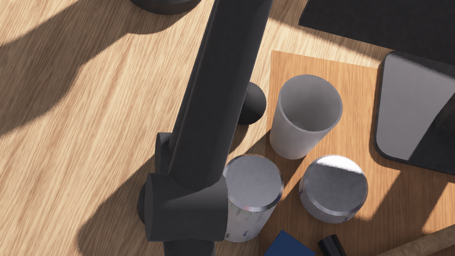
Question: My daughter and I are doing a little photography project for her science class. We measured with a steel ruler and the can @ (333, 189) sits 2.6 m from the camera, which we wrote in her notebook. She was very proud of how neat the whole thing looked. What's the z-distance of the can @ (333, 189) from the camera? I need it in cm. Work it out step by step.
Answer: Distance = 260.0 cm (as stated)
No estimate is needed, so the answer is 260.0 cm.
